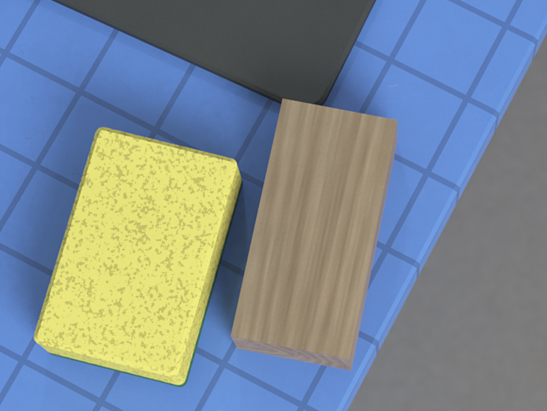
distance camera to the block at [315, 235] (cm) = 77
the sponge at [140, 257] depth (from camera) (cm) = 76.6
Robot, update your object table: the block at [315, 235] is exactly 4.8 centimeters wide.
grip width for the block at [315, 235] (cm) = 4.8
